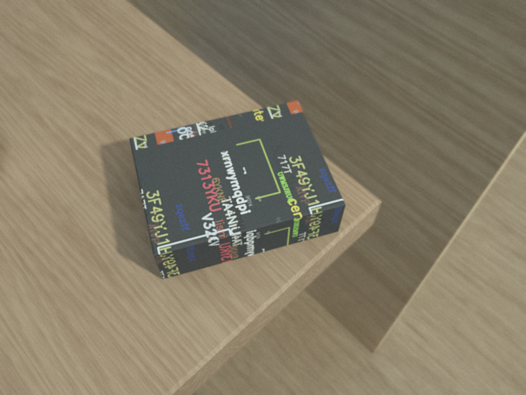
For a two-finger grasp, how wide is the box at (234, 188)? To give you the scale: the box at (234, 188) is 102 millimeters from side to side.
102 millimeters
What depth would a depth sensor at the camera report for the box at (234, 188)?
270 millimeters
